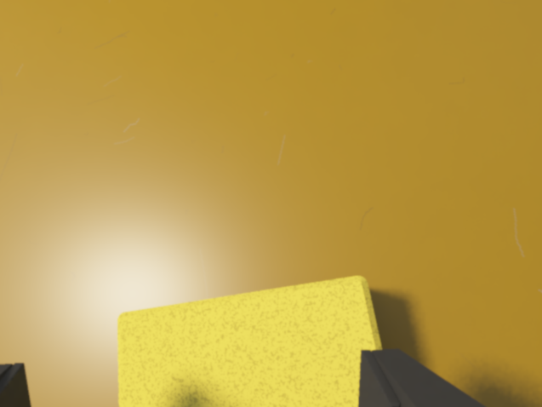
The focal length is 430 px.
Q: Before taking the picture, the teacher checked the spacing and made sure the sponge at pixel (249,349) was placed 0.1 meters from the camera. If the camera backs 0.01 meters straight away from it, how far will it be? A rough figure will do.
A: That would be 0.11 meters.
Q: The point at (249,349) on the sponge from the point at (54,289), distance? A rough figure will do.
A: Straight line: 0.08 meters.
